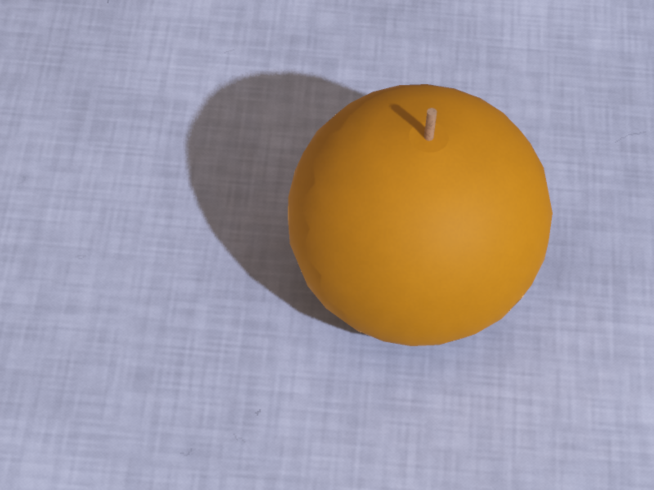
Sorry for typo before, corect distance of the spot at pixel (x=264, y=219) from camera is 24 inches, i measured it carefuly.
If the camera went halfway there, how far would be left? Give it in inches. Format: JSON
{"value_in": 12}
